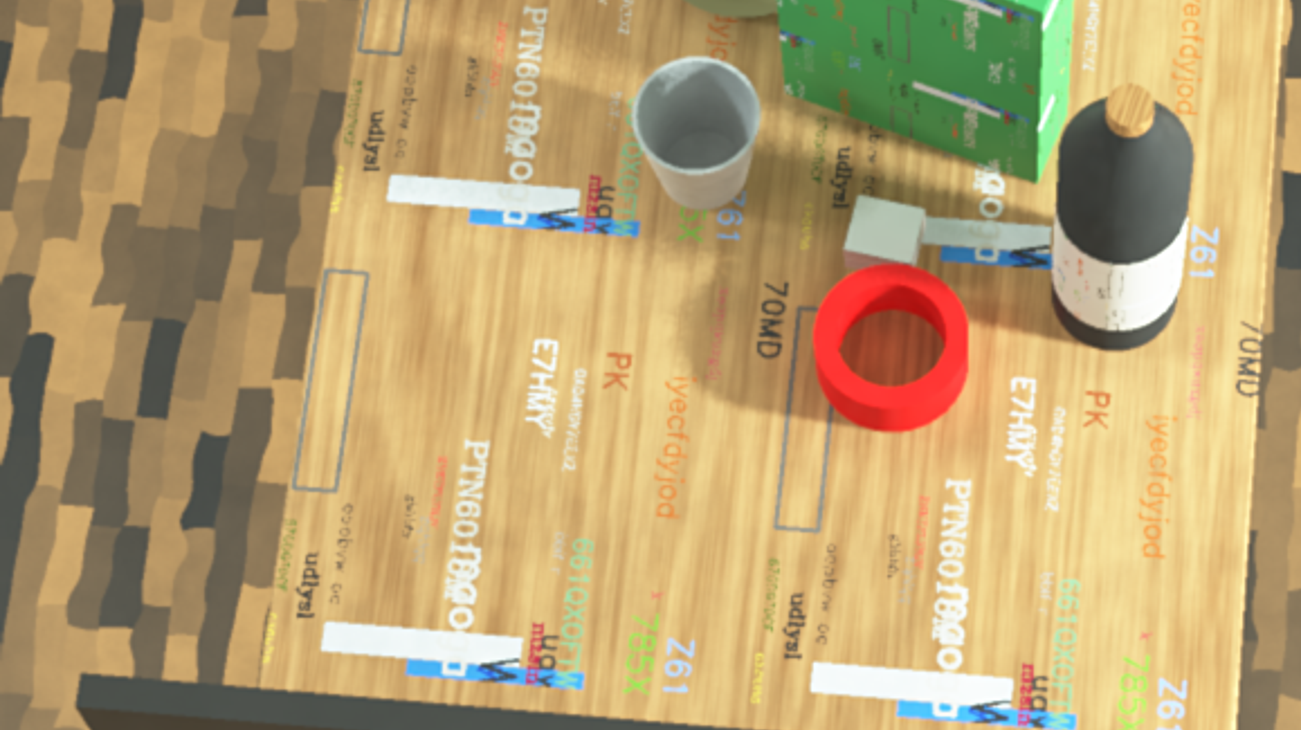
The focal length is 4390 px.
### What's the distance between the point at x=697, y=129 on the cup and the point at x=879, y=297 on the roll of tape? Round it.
0.2 m

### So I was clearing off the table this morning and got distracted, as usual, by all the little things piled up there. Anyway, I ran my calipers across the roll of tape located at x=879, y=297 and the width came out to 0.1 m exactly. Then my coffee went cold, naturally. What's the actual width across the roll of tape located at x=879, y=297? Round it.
0.1 m

